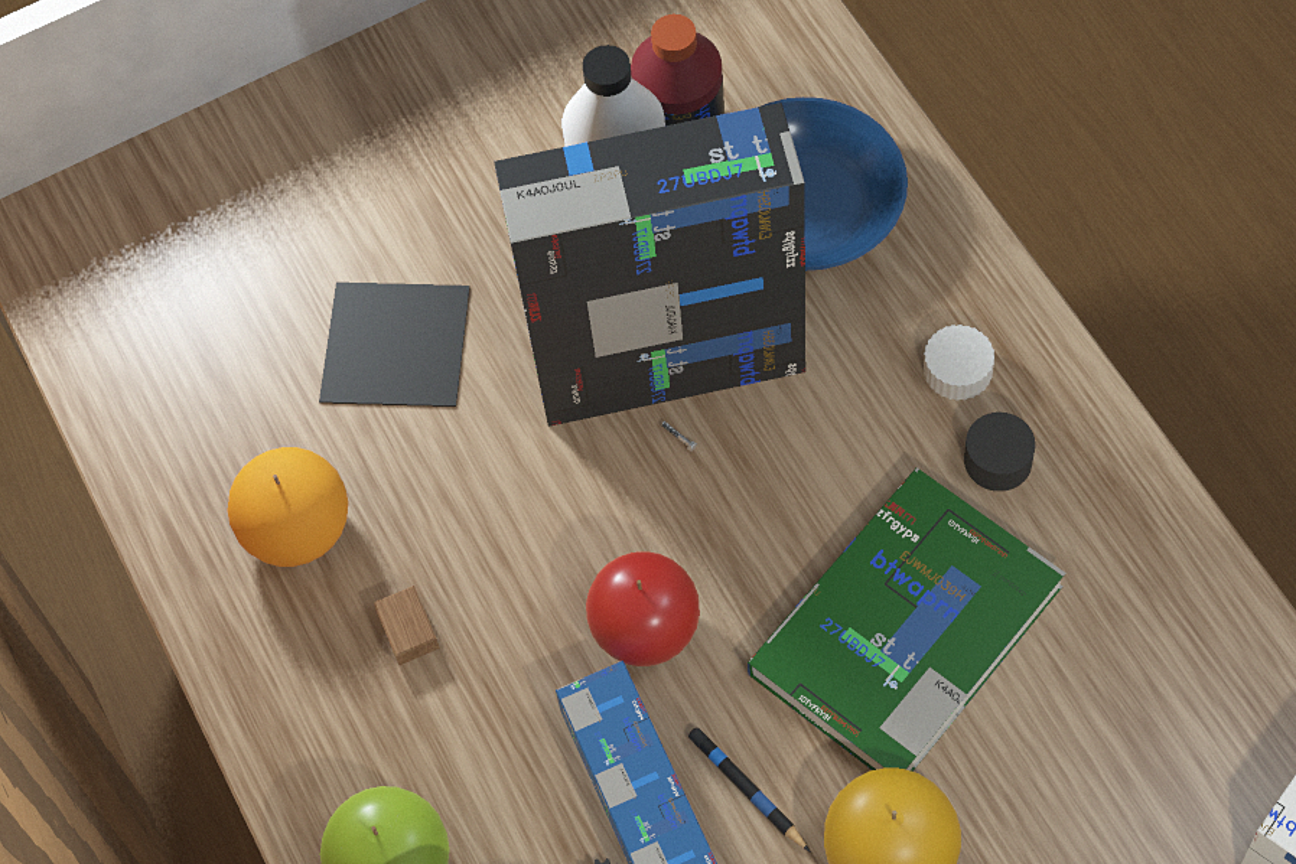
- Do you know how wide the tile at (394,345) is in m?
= 0.09
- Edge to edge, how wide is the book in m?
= 0.12
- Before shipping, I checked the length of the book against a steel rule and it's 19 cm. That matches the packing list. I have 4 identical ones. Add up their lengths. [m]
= 0.76
